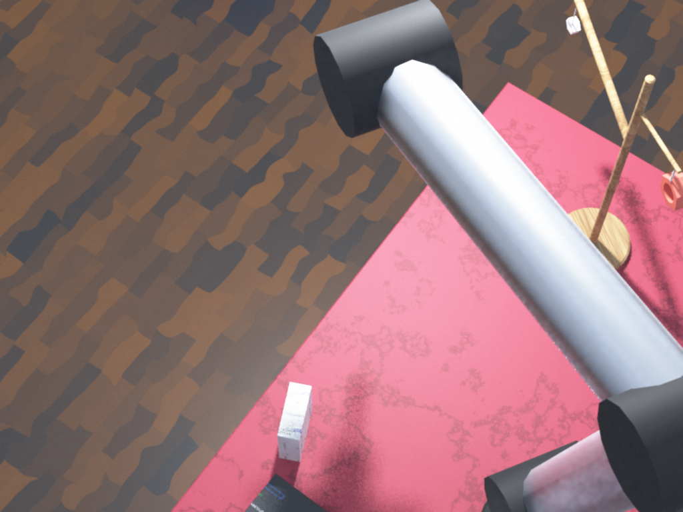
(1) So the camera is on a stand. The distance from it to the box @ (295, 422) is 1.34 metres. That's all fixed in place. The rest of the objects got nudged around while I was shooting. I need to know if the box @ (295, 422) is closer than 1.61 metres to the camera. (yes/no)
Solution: yes
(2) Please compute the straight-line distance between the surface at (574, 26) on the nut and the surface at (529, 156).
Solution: 0.21 metres
